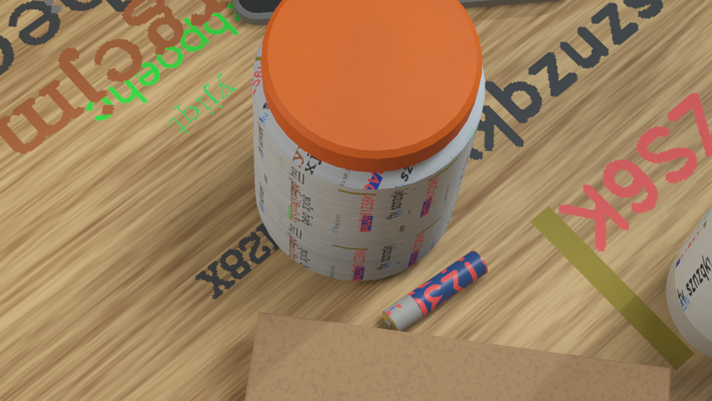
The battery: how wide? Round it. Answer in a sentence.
I'd put it at 1 cm.

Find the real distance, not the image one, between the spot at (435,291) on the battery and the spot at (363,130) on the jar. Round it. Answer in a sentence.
I get 11 cm.

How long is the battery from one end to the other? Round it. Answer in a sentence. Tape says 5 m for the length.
It looks closer to 5 cm, so I'd double-check that 5 m.

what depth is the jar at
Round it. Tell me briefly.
50 cm, roughly.

